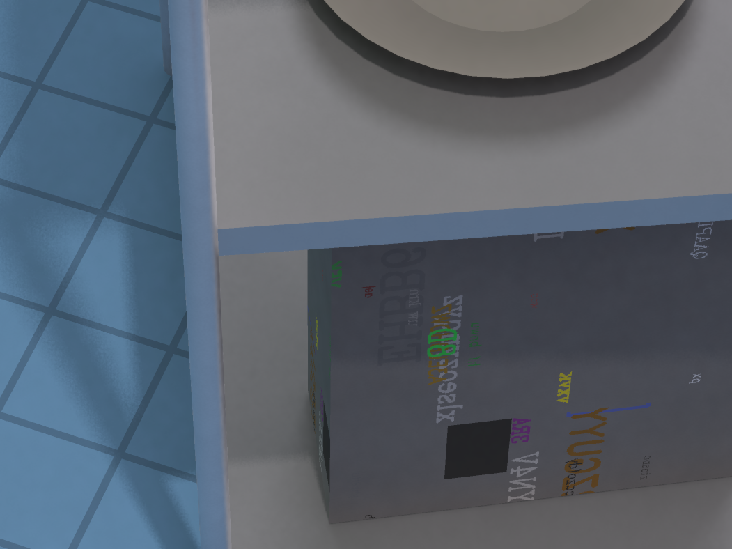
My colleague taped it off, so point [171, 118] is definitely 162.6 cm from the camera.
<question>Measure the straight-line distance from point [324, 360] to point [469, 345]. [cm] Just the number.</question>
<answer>7.1</answer>
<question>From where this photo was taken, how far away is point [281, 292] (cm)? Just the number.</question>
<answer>153.7</answer>
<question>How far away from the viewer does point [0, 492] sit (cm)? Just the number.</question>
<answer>148.5</answer>
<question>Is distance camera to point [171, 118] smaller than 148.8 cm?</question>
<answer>No</answer>
